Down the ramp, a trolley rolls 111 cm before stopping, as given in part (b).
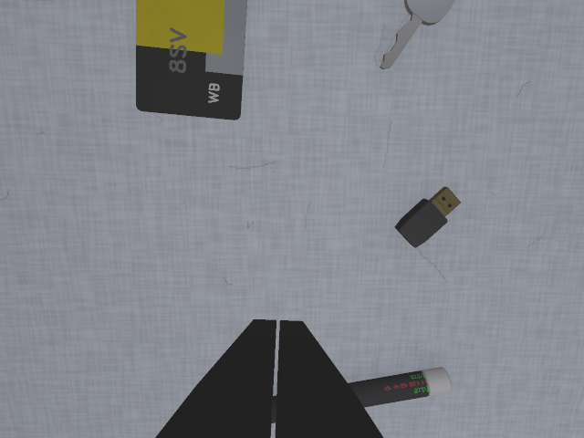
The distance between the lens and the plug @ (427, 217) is 19 cm.
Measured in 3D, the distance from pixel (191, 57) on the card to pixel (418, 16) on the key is 12 cm.
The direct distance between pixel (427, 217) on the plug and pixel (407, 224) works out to 1 cm.
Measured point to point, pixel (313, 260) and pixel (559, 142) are 15 cm apart.
